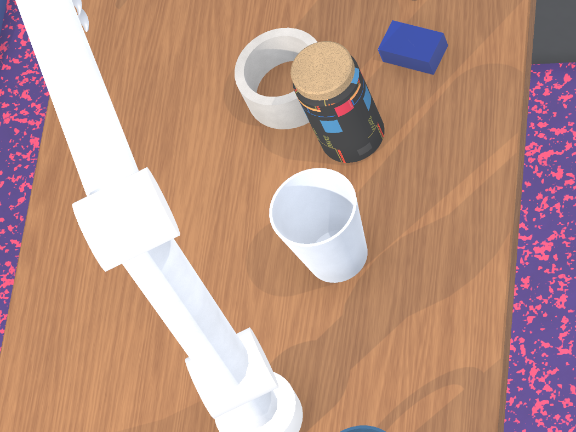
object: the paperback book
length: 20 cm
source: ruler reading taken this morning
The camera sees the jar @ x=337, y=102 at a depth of 232 cm.
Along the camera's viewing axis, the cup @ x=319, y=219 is 236 cm out.
